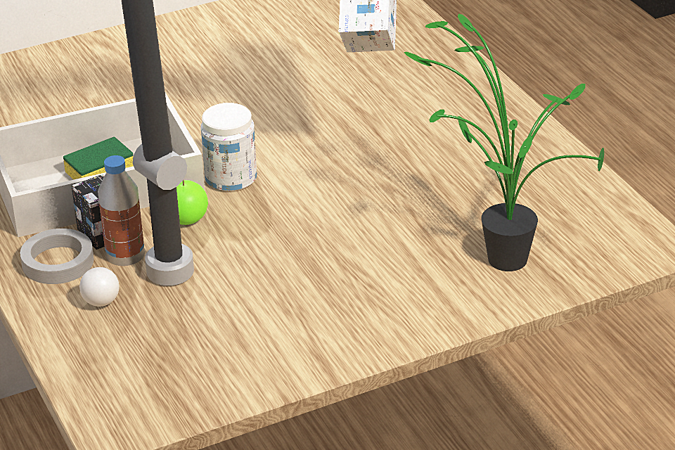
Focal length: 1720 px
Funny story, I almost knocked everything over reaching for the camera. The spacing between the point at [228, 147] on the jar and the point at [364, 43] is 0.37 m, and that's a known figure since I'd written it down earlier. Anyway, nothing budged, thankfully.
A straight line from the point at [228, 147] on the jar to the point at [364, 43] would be 0.37 m long.
